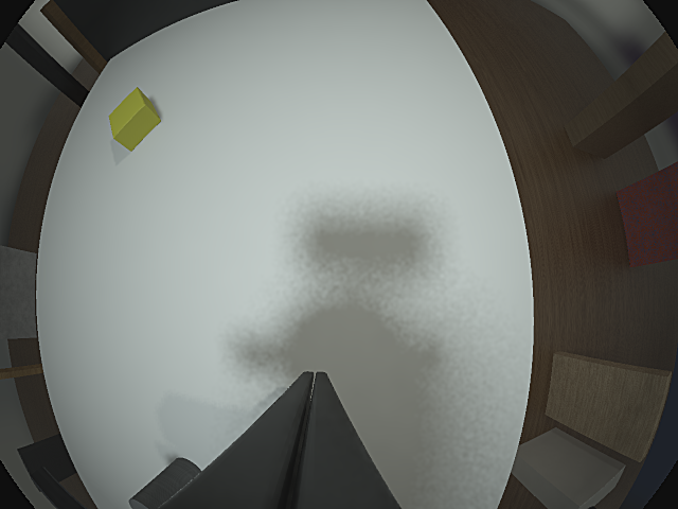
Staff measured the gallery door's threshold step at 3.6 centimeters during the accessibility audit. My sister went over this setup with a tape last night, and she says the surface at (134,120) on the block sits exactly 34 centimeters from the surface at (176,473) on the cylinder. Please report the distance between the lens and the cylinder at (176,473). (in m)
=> 0.118 m
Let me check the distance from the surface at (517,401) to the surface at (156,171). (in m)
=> 0.396 m
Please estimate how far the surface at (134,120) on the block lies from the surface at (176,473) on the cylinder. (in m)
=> 0.34 m
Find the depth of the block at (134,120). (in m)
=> 0.166 m
